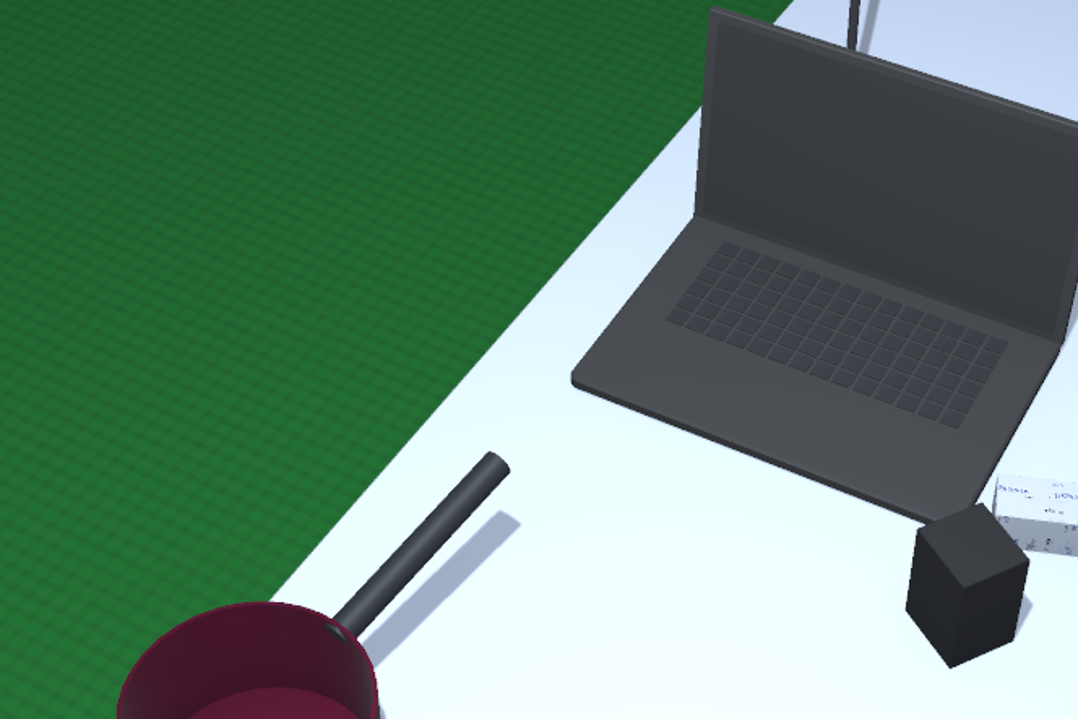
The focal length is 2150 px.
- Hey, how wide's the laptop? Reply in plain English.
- Looks like 0.34 metres.
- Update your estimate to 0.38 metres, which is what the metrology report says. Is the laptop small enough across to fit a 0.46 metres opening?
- Yes
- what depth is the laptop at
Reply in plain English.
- 2.06 metres.
